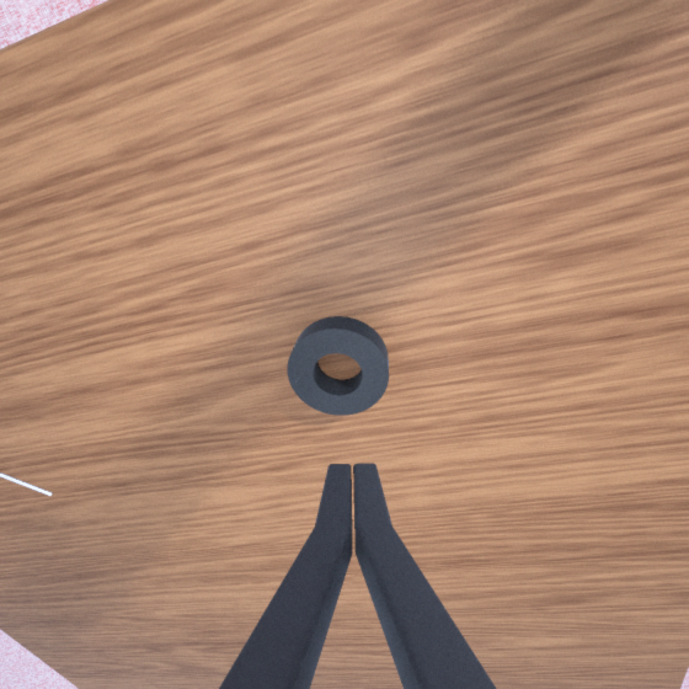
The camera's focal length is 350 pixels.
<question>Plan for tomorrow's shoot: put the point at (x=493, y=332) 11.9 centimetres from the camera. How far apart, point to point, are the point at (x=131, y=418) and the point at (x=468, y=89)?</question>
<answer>31.9 centimetres</answer>
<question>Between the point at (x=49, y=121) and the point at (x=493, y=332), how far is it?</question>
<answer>27.9 centimetres</answer>
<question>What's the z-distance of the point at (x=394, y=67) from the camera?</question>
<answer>16.4 centimetres</answer>
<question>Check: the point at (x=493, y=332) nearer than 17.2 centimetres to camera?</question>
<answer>No</answer>
